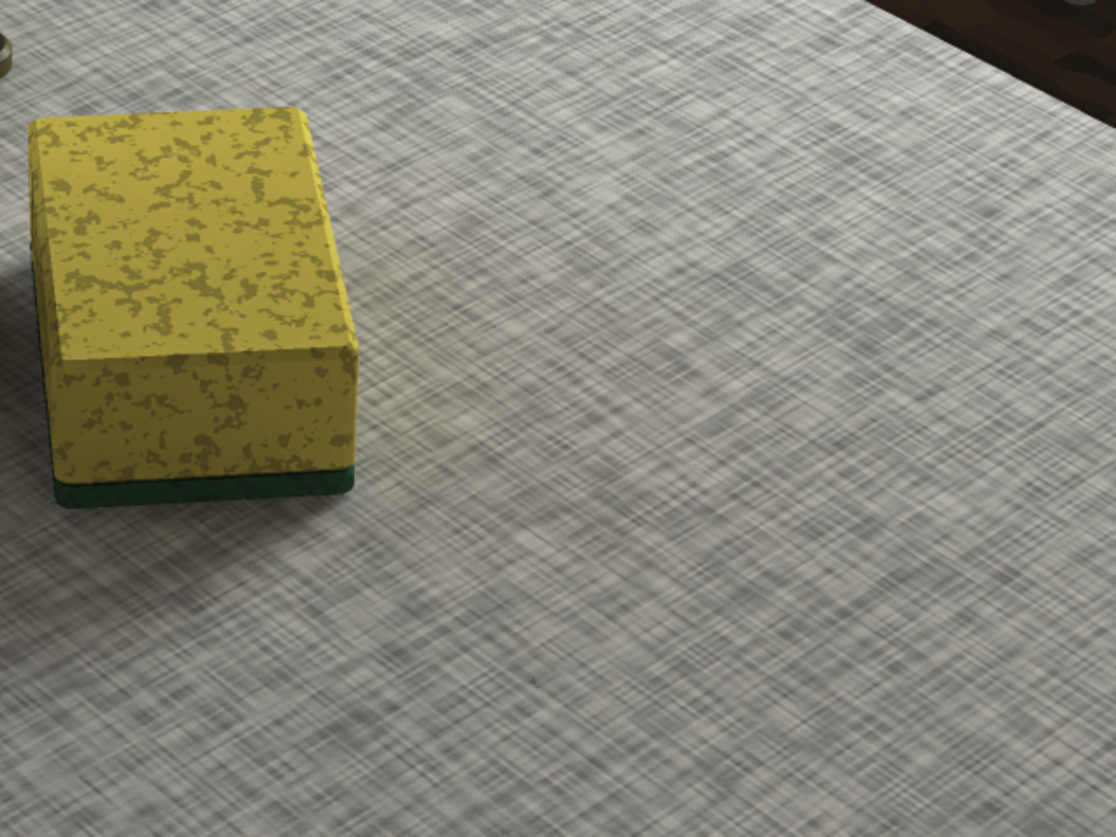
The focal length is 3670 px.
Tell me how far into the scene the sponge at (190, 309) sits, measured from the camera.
around 78.8 cm

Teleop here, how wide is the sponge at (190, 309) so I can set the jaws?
around 6.7 cm

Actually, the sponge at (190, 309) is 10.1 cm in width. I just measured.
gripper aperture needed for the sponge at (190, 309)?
10.1 cm

